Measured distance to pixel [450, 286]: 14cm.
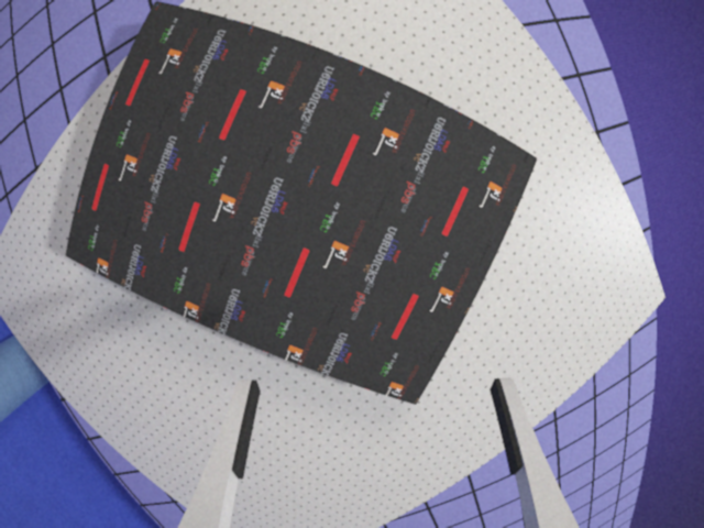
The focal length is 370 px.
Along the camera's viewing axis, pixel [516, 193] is 13.3cm out.
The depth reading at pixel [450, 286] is 14cm.
